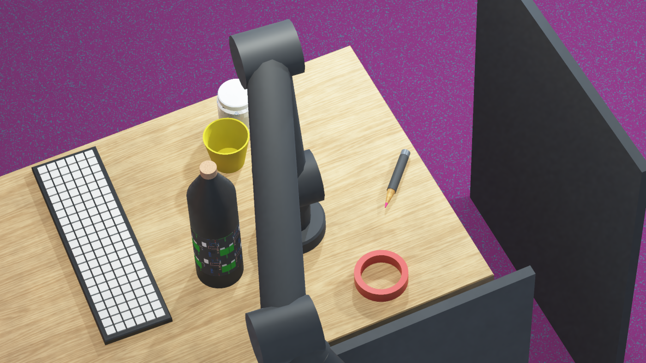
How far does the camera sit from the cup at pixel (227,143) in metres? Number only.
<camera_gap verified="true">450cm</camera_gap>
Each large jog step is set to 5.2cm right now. 4.5
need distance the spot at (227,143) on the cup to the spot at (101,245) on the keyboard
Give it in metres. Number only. 0.34
